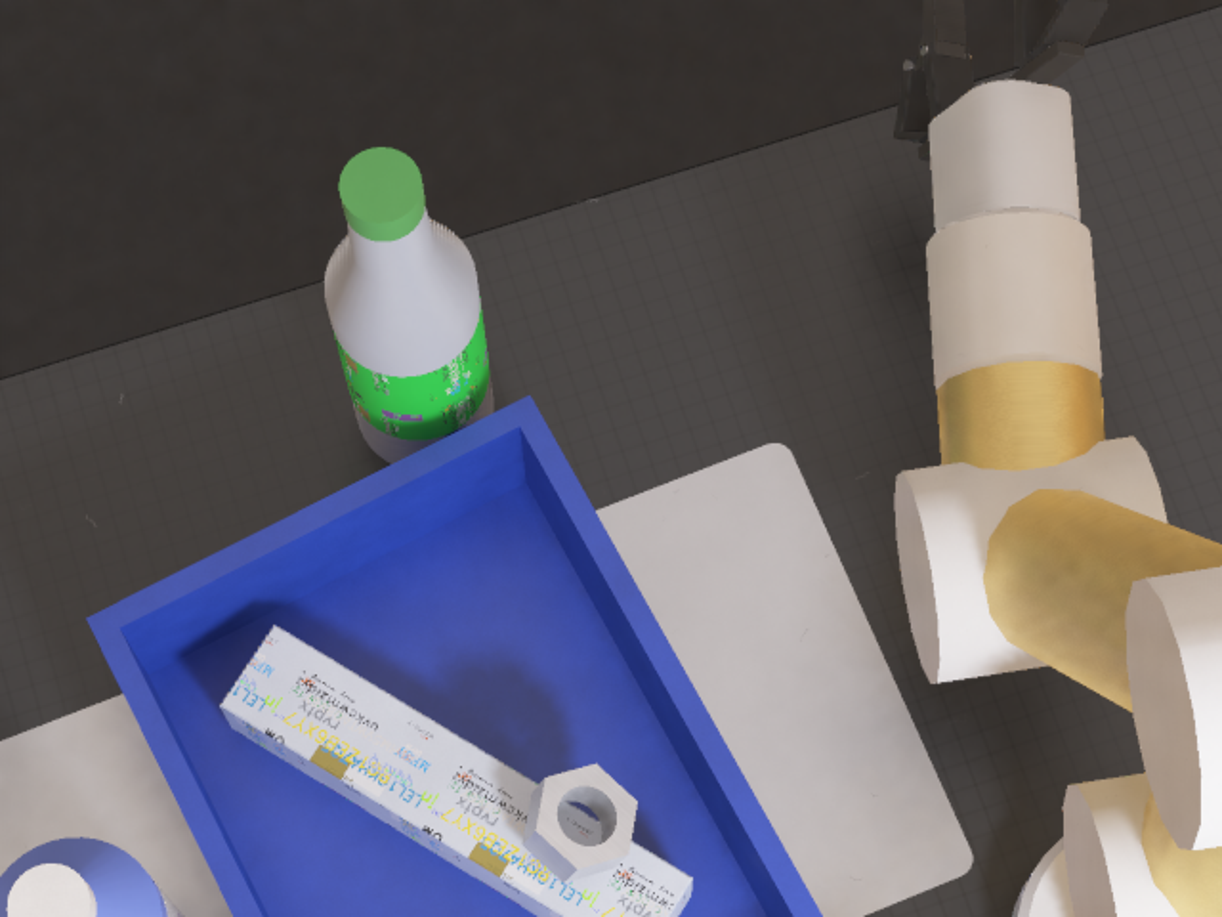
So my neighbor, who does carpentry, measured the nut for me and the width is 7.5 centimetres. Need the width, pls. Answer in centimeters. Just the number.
7.5
